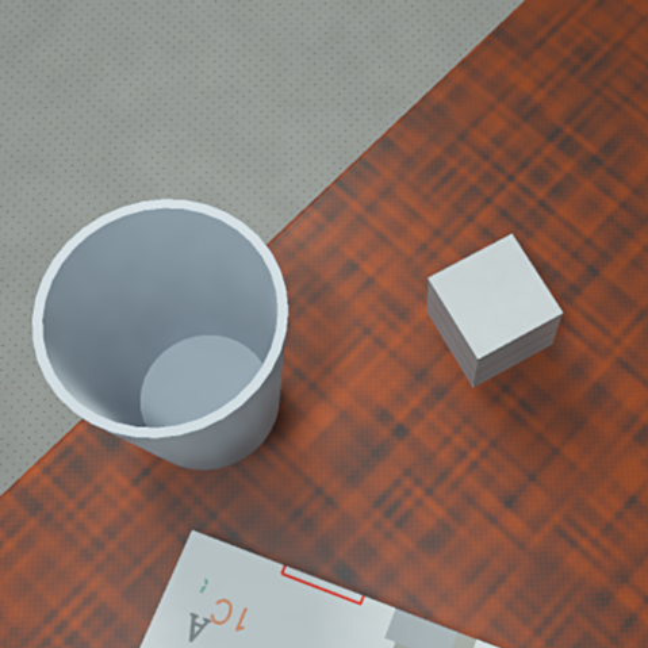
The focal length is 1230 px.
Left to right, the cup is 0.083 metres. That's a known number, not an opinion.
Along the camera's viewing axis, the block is 0.464 metres out.
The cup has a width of 0.083 metres.
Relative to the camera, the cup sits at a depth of 0.48 metres.
